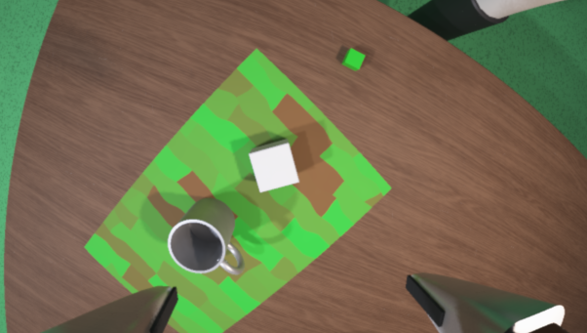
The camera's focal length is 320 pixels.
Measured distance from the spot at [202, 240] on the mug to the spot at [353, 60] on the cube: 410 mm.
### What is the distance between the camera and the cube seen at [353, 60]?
around 491 mm

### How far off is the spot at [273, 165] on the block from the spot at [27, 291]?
around 731 mm

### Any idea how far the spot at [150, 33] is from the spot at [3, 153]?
around 1627 mm

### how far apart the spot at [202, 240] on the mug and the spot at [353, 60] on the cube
410 mm

